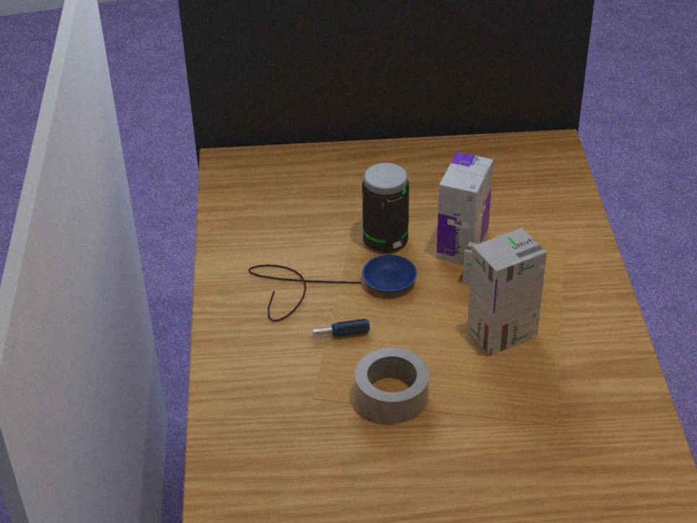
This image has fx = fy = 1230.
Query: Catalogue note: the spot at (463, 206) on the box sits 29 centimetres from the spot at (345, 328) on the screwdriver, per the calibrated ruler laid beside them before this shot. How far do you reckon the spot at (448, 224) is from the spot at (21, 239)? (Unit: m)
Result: 0.81 metres
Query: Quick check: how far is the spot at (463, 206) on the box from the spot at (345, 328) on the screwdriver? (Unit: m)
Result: 0.29 metres
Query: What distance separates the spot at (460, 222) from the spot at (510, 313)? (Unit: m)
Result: 0.22 metres
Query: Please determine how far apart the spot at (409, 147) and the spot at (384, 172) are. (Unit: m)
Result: 0.32 metres
